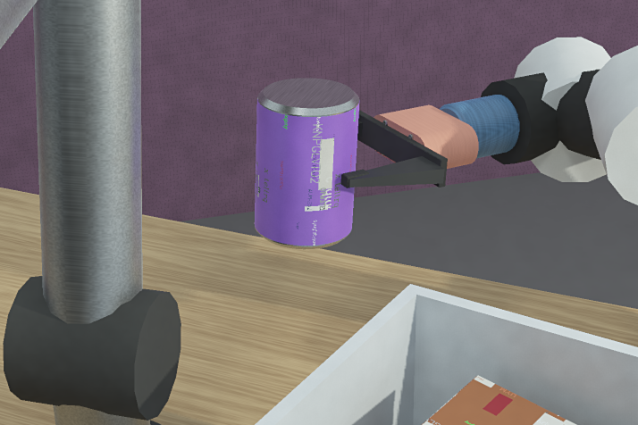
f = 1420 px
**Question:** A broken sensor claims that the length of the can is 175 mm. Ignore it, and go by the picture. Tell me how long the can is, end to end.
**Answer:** 126 mm.

